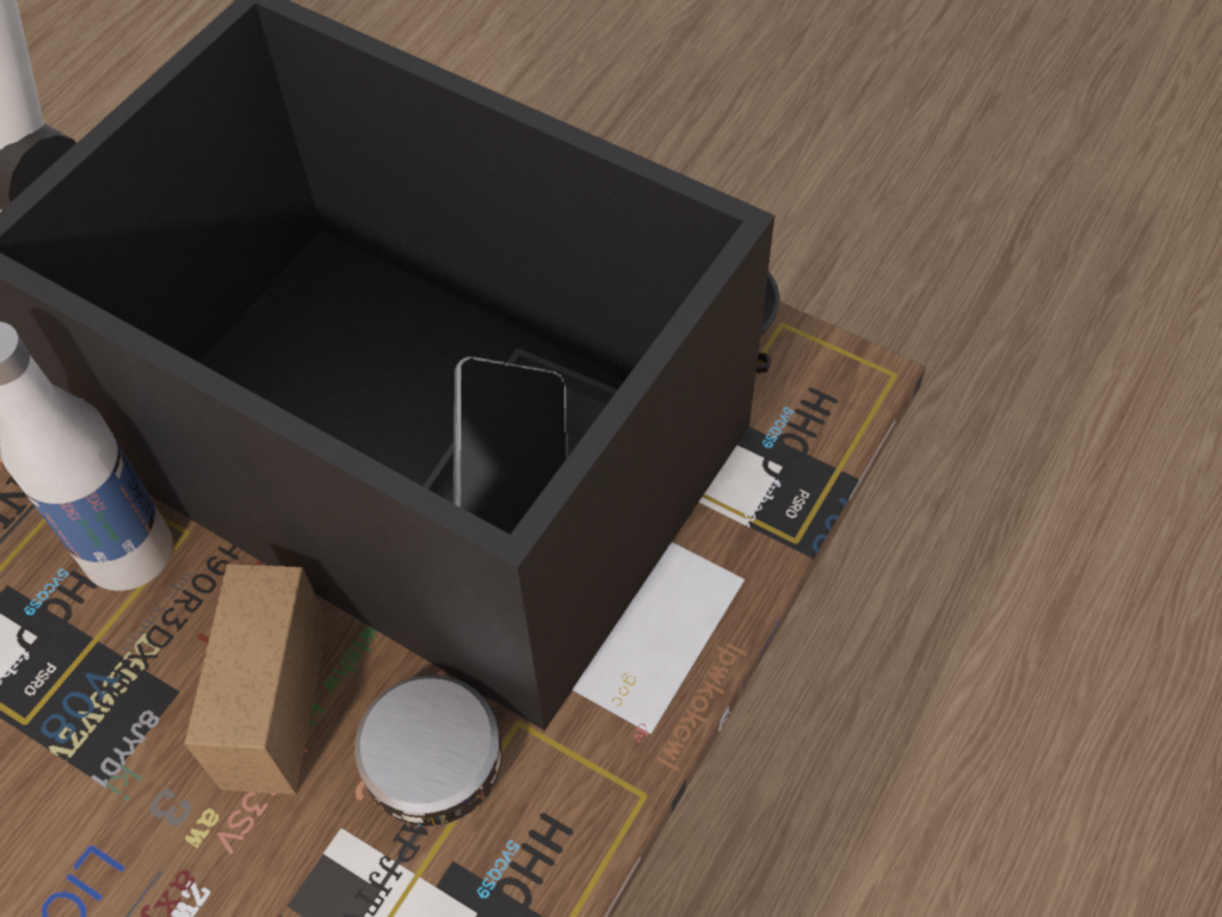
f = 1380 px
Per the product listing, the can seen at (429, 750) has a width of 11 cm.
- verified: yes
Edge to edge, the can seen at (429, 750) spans 11 cm.
